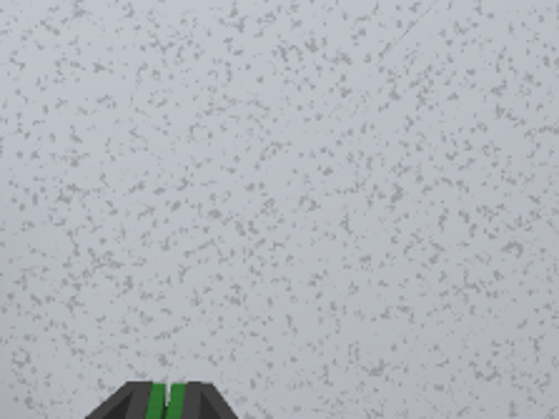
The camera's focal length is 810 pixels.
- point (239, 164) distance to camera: 10 inches
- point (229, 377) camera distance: 11 inches
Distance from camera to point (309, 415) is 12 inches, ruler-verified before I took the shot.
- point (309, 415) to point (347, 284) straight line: 2 inches
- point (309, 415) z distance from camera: 12 inches
